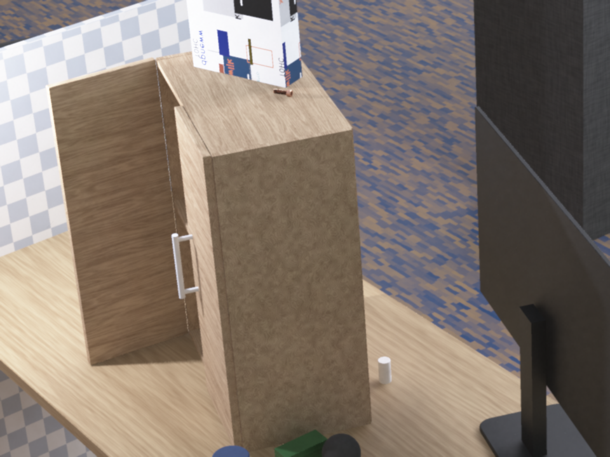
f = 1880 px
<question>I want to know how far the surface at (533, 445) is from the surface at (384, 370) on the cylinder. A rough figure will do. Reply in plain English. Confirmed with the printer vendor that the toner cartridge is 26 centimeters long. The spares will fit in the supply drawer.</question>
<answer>Roughly 36 centimeters in a straight line.</answer>
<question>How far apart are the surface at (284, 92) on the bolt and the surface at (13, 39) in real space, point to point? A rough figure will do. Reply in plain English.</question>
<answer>Roughly 427 centimeters.</answer>
